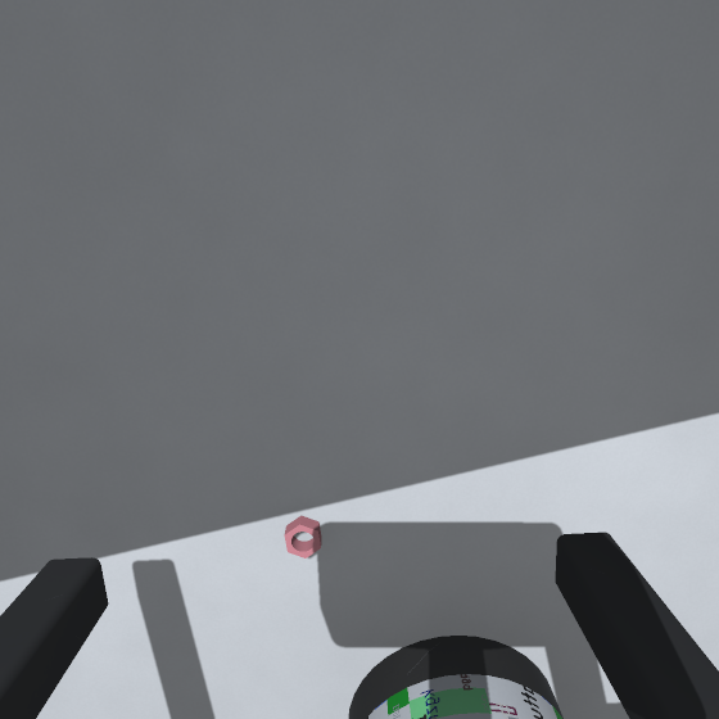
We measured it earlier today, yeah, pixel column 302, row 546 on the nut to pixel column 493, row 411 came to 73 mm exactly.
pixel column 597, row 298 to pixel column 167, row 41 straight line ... 133 mm
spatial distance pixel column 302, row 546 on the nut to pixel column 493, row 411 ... 73 mm
